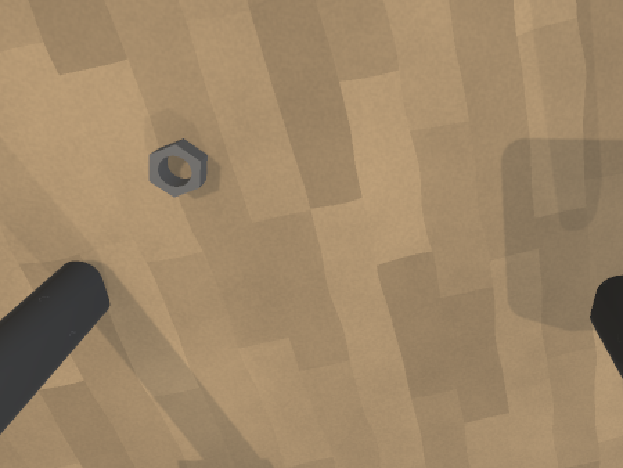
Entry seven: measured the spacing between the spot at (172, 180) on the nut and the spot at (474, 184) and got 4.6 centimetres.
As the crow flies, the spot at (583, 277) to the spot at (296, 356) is 5.3 centimetres.
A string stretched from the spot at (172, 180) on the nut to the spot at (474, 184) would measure 4.6 centimetres.
